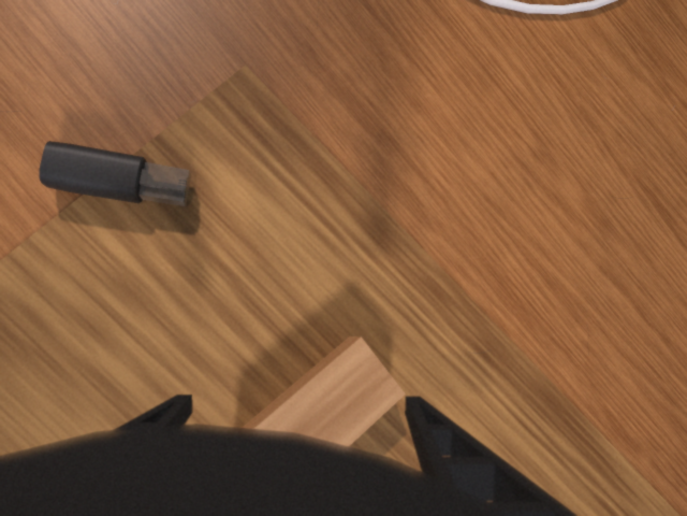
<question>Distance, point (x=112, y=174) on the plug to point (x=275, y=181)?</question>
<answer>0.056 m</answer>
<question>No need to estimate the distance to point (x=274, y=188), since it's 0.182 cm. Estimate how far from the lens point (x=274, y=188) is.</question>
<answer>Roughly 0.182 m. The 0.182 cm figure must have the wrong number or unit.</answer>
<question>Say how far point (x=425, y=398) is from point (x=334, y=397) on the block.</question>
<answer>0.043 m</answer>
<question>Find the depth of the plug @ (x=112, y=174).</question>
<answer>0.156 m</answer>
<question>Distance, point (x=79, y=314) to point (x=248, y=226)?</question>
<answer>0.064 m</answer>
